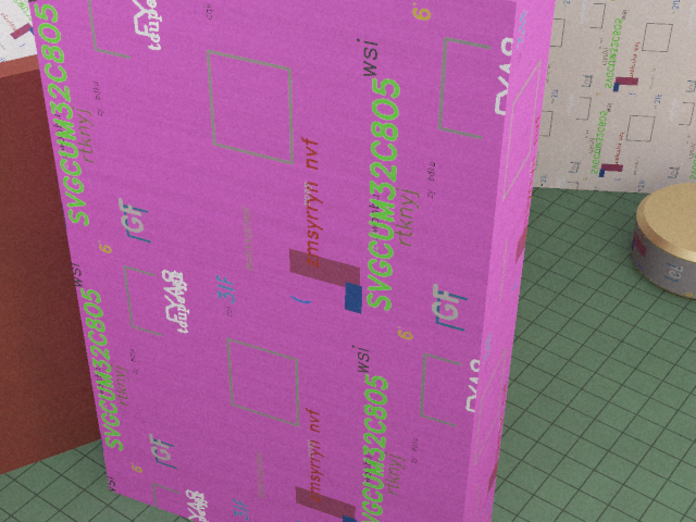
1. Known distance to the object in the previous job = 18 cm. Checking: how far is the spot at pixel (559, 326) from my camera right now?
approximately 71 cm
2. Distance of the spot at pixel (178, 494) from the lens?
approximately 58.4 cm
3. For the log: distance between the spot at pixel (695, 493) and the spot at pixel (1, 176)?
approximately 37.1 cm
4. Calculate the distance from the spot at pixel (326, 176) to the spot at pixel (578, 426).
approximately 27.7 cm
